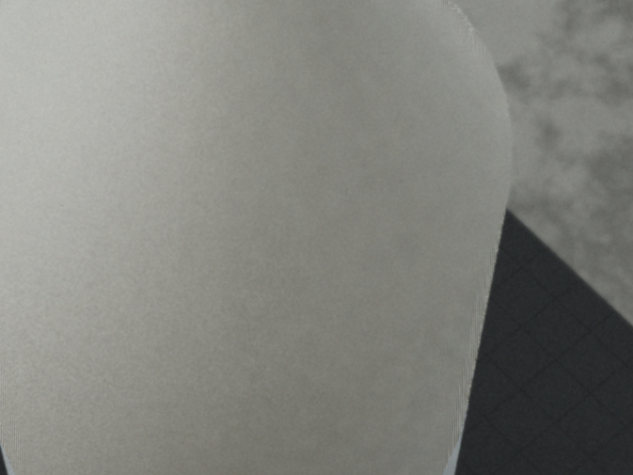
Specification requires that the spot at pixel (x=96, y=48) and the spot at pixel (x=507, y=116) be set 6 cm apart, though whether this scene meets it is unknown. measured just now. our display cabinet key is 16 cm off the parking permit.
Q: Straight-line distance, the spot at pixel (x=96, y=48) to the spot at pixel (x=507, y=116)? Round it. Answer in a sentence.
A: Going straight from the spot at pixel (x=96, y=48) to the spot at pixel (x=507, y=116) covers 7 cm.
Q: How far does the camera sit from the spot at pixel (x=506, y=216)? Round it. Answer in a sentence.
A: The distance between the lens and the spot at pixel (x=506, y=216) is 58 cm.
